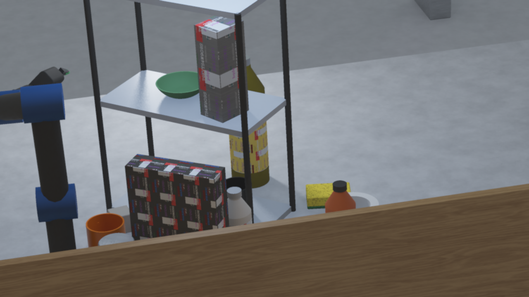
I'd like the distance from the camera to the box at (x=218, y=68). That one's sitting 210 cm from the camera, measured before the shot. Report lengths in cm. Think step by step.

Depth ≈ 210.0 cm (your figure)
No estimate is needed, so the answer is 210.0 cm.
